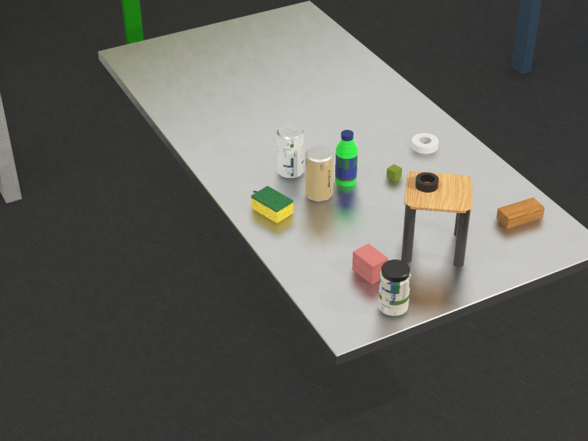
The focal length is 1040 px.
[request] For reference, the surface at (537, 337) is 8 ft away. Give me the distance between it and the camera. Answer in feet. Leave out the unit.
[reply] 8
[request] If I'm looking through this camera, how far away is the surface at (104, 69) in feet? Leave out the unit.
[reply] 11
